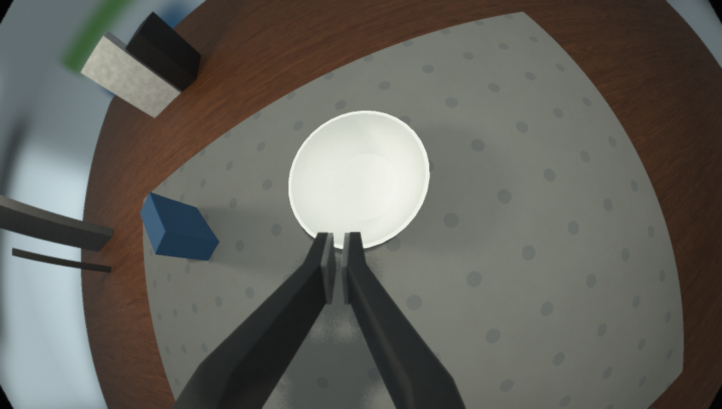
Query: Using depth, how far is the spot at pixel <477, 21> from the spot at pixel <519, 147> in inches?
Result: 8 inches
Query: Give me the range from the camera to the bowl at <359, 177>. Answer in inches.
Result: 9.6 inches
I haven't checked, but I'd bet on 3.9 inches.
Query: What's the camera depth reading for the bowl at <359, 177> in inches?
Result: 9.6 inches
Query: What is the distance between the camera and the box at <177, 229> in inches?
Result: 8.8 inches
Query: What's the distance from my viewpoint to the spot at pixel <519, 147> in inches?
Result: 8.2 inches
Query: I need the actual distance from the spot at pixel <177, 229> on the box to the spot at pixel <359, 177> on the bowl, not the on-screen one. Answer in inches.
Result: 8.2 inches
